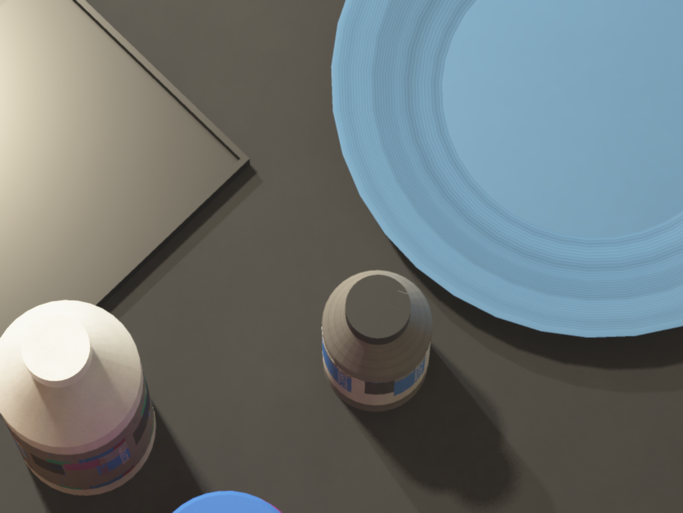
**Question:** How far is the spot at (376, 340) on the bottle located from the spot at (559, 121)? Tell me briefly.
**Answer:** 0.6 ft

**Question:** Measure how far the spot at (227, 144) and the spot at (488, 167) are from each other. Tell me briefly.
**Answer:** Roughly 0.4 ft.

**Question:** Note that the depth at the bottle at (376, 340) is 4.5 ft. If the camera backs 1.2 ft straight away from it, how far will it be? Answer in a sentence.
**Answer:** Going by the figure you gave, it's 5.7 ft.

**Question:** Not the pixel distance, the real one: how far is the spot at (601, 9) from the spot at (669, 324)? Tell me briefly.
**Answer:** 0.6 ft

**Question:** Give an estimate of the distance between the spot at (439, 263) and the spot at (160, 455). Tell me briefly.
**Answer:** 0.5 ft

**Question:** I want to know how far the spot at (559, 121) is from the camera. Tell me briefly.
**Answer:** 4.9 ft.

